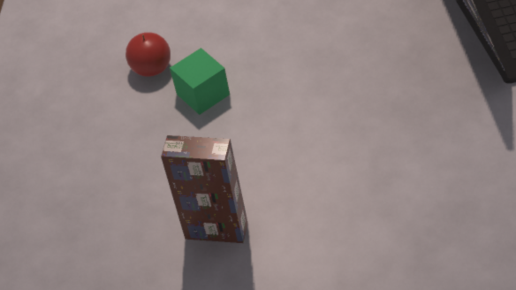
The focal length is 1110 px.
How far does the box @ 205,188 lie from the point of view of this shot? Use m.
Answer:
1.48 m
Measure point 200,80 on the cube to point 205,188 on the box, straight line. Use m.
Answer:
0.27 m
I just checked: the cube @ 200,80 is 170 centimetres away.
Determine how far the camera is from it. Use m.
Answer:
1.7 m
